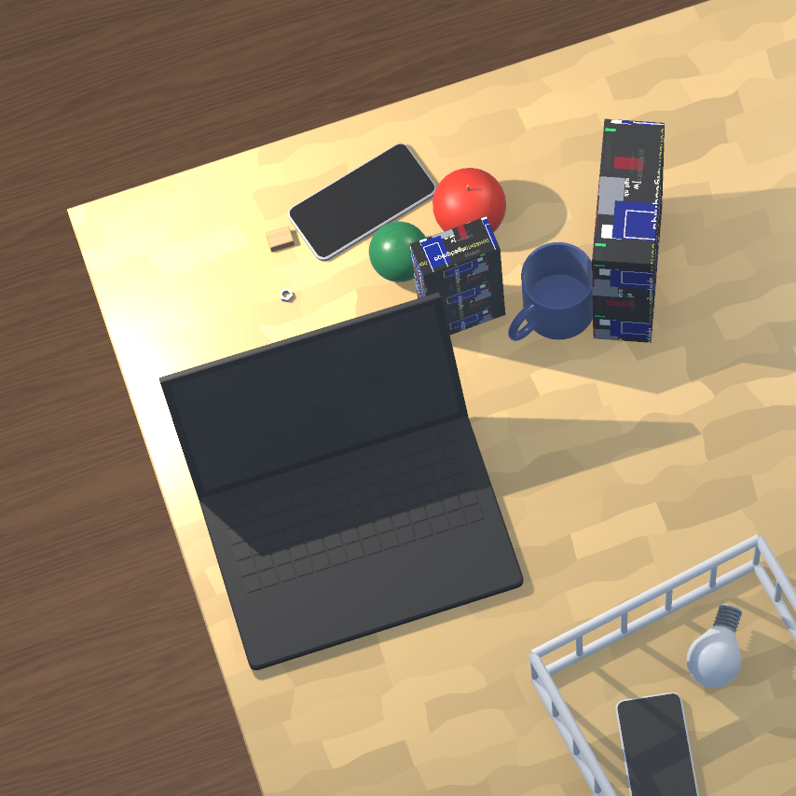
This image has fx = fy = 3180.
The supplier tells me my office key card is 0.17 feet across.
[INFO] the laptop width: 1 foot
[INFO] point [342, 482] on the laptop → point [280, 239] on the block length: 1 foot
